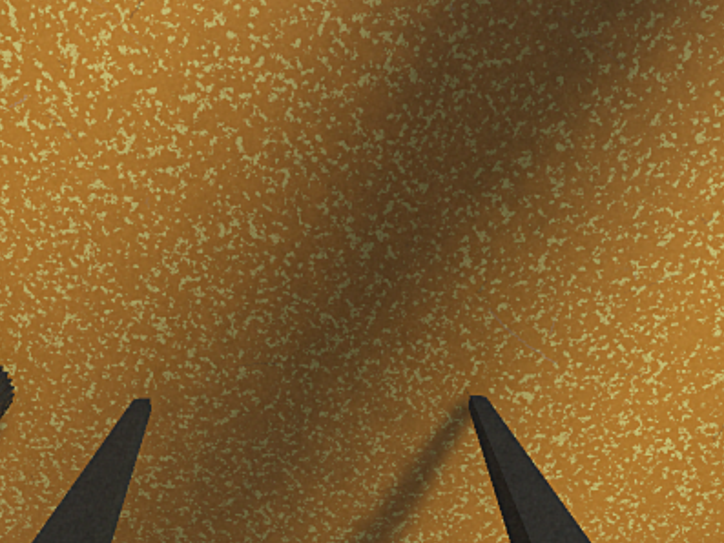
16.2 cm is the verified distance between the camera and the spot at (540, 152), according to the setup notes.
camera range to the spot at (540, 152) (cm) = 16.2
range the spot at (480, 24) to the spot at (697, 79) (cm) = 4.9
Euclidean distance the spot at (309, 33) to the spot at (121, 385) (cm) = 10.2
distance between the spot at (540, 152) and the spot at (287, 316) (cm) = 7.2
